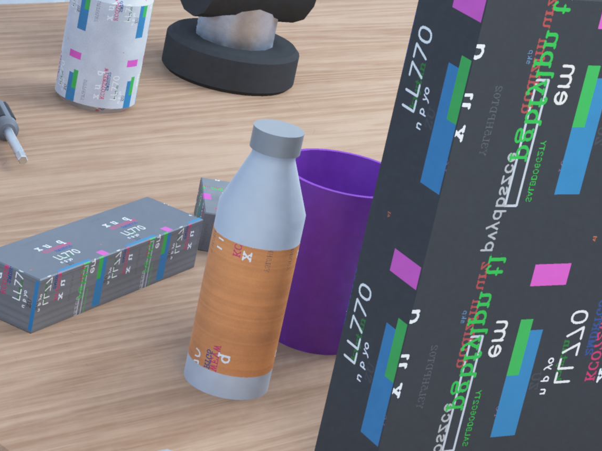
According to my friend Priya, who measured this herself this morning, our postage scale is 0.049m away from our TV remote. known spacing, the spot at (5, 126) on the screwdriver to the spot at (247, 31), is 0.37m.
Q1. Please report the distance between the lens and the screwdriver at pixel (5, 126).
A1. The depth is 1.764m.

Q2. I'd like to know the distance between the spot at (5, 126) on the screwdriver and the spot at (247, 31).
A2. According to the information above, 0.37m.

